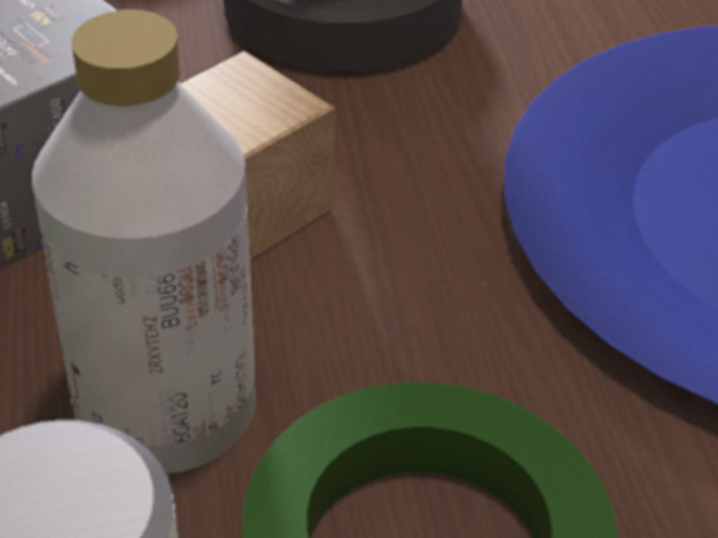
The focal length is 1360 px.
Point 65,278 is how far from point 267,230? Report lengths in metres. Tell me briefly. About 0.14 m.
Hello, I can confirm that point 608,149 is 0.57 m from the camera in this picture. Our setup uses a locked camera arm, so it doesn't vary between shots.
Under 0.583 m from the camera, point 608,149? yes
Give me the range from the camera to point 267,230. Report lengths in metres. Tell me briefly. 0.525 m.
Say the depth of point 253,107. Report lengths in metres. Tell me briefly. The camera is 0.513 m from point 253,107.
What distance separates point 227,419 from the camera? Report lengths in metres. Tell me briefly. It's 0.448 m away.
